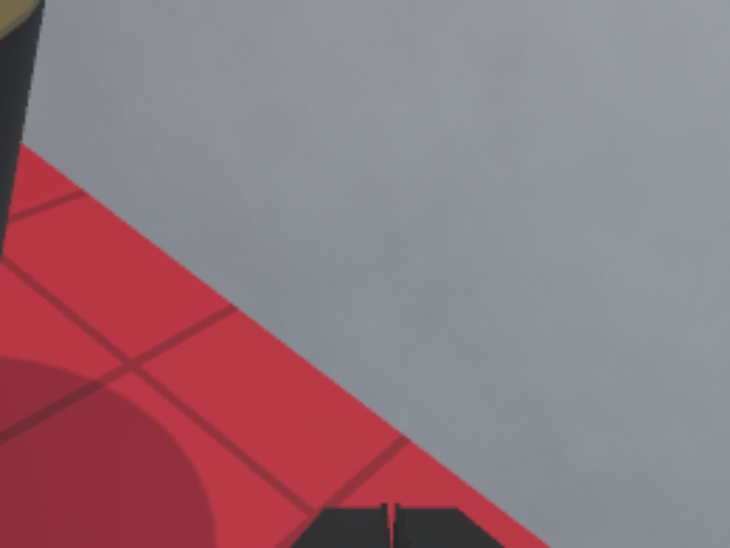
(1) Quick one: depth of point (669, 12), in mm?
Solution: 412 millimeters
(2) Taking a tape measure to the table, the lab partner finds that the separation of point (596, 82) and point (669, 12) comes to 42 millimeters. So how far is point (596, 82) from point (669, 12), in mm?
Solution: 42 millimeters
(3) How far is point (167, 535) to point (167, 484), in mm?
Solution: 12 millimeters
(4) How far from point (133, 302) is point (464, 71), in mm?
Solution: 276 millimeters
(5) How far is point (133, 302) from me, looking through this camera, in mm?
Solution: 234 millimeters
